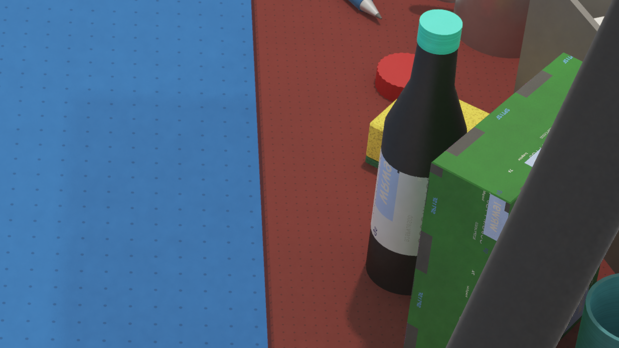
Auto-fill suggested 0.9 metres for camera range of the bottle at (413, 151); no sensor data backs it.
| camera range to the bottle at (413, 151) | 1.6 metres |
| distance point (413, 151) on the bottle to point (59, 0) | 1.9 metres |
